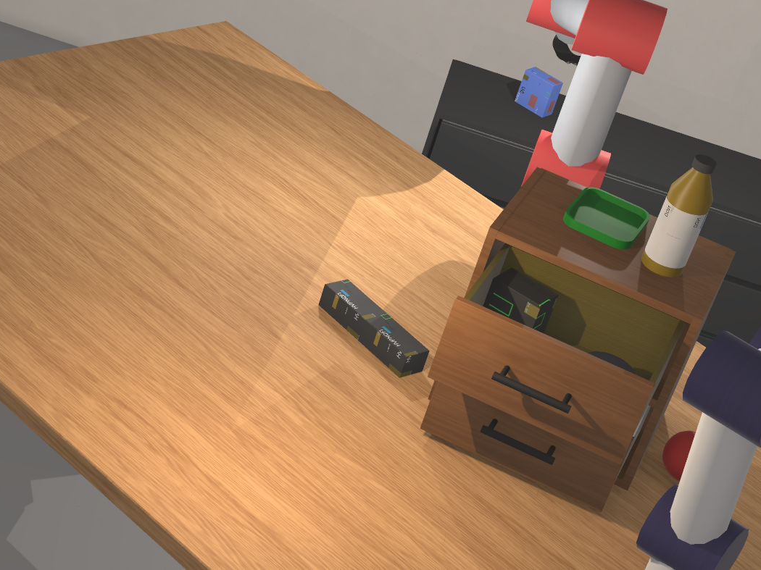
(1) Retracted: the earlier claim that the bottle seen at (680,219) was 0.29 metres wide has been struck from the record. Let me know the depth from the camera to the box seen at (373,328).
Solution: 2.77 metres
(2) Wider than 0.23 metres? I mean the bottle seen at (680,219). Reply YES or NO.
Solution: NO
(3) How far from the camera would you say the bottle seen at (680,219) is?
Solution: 2.54 metres
